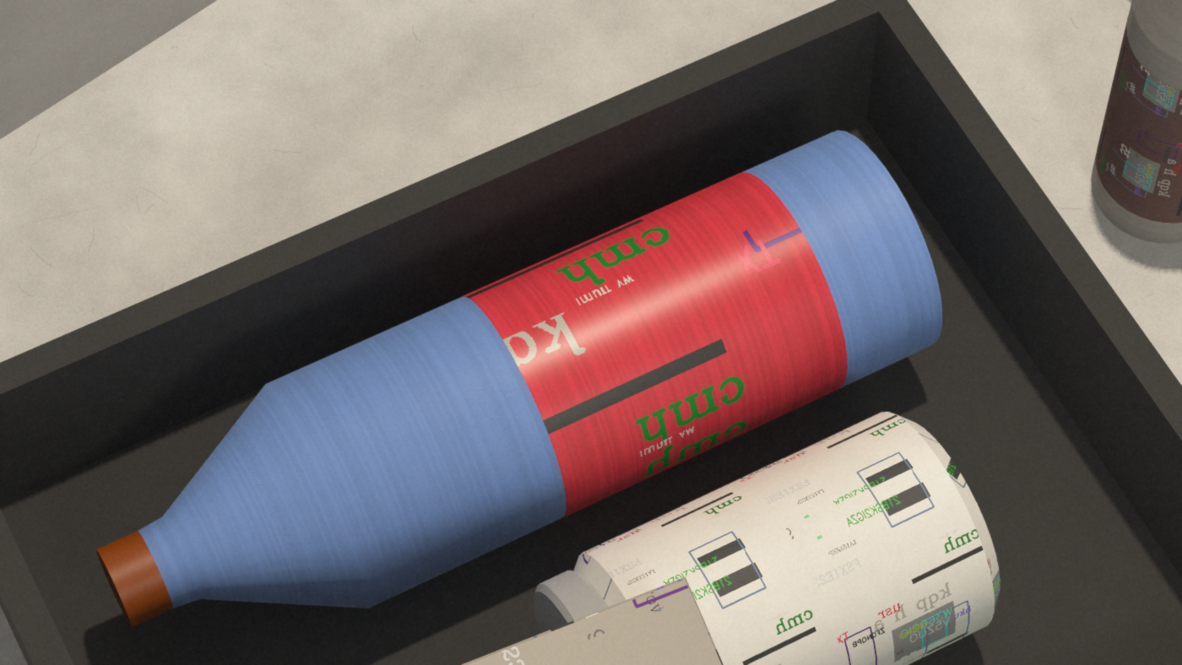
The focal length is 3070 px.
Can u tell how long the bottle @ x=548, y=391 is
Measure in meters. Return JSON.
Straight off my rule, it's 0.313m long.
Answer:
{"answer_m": 0.313}
